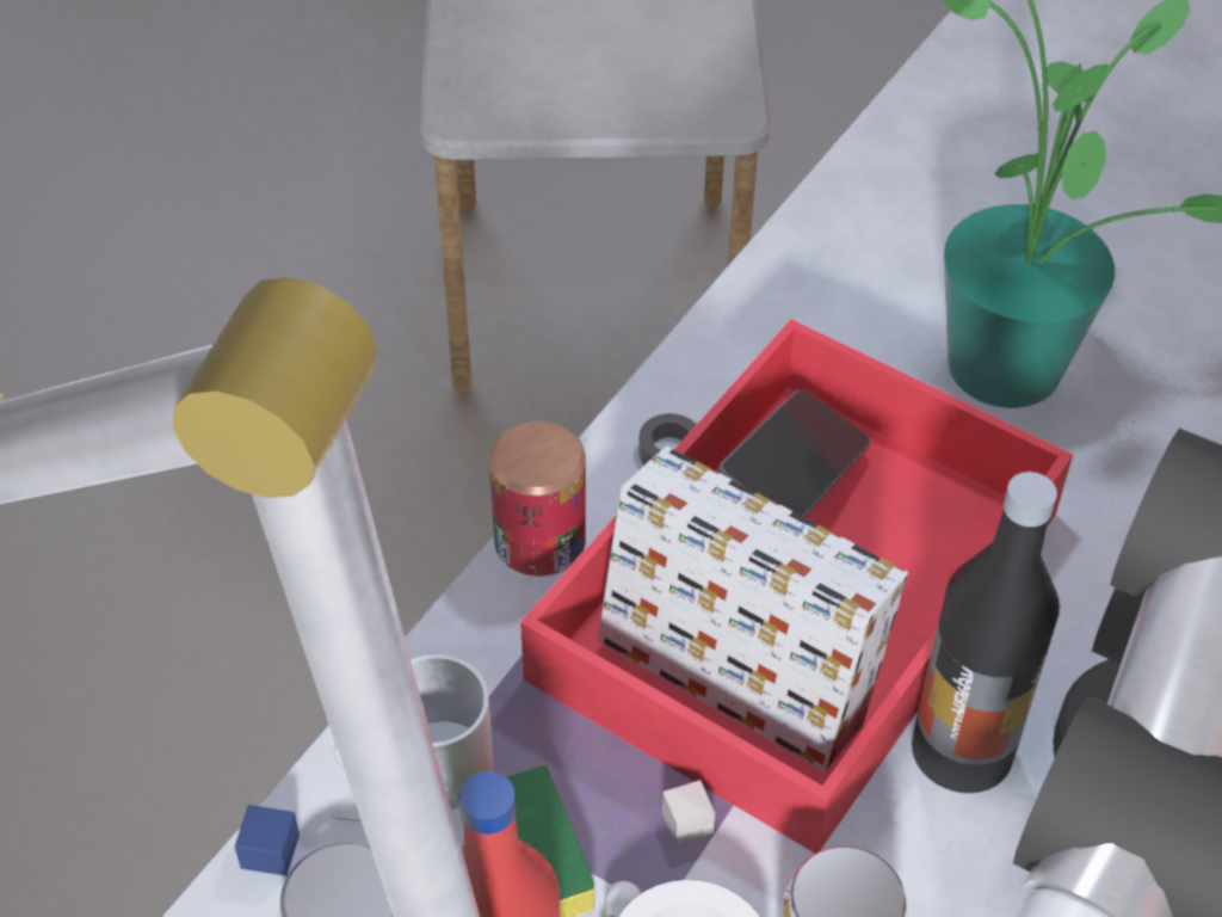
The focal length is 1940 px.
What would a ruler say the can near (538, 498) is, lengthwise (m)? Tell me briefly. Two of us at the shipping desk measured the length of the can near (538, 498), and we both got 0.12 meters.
0.12 meters.
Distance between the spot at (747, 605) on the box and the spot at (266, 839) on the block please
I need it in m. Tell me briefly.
I get 0.36 meters.
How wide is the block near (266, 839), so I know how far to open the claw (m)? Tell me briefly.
0.04 meters
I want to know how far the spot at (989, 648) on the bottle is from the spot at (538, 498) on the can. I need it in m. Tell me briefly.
0.35 meters
